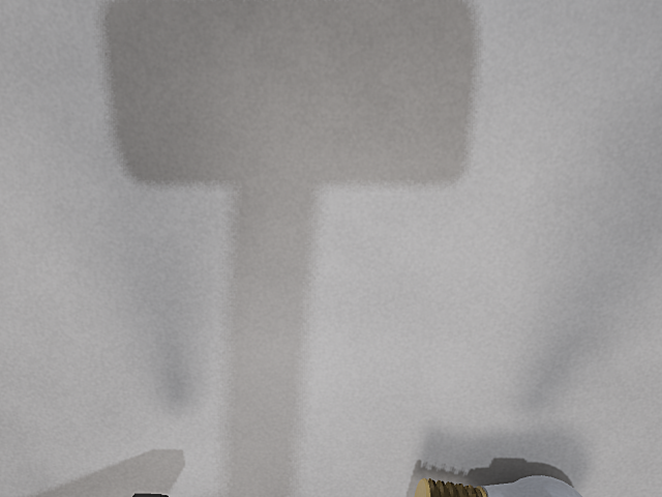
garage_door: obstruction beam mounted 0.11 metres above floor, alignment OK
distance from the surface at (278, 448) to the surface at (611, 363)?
Somewhere around 0.067 metres.
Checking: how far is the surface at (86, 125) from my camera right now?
I'd say 0.108 metres.
